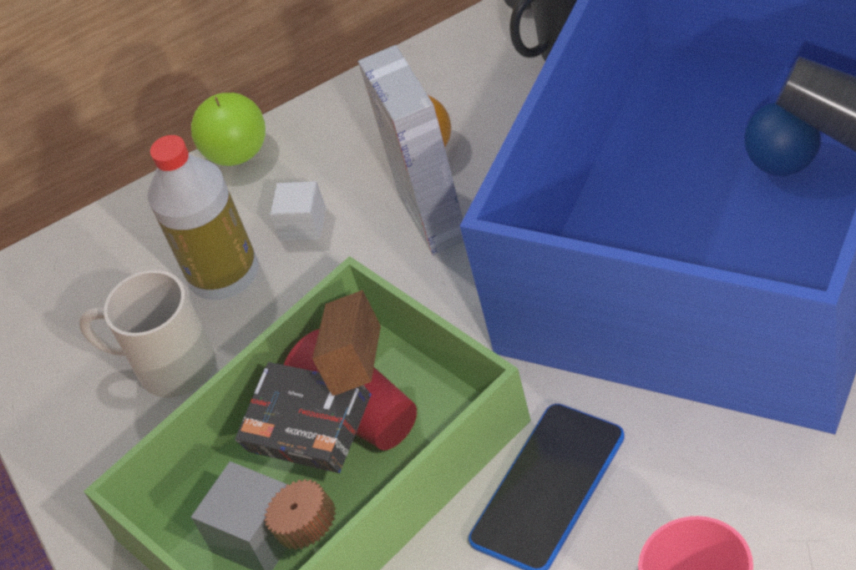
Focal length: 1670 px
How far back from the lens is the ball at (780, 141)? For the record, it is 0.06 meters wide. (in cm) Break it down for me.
True size = 6.0 cm (as stated)
Edges: (748, 123), (810, 163)
Size in pixels = sqrt((810 - 748)^2 + (163 - 123)^2) = 74 px
Depth = focal length * true size / size in pixels = 1670 * 6.0 / 74 = 135.4 cm
